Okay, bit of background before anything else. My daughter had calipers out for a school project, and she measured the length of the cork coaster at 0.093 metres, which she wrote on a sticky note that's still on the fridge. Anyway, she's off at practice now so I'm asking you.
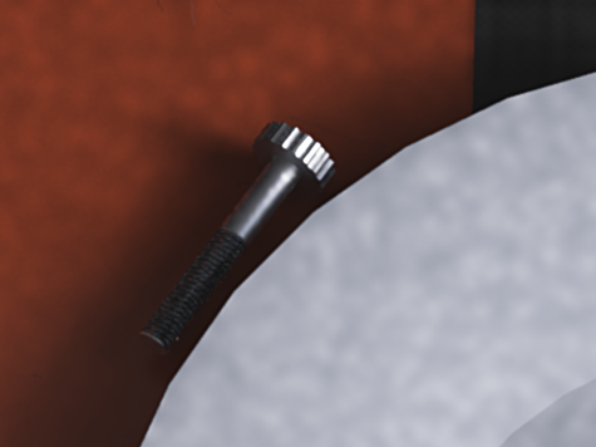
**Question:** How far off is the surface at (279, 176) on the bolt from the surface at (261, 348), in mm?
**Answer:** 34 mm or so.

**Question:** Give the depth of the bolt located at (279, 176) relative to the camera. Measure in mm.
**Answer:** 586 mm, roughly.

